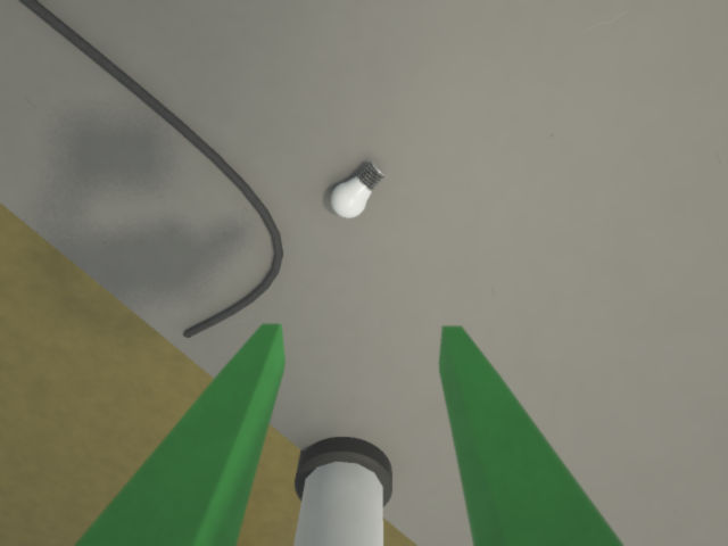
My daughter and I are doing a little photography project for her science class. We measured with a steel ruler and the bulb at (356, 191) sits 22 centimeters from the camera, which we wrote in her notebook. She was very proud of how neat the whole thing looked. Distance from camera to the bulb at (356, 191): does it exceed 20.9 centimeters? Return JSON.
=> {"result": true}
